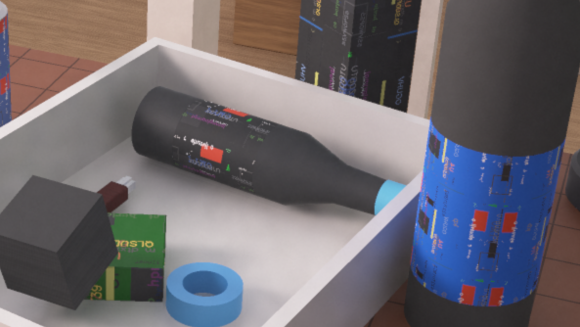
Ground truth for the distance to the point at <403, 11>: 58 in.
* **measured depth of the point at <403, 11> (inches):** 58
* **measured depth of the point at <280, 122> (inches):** 59
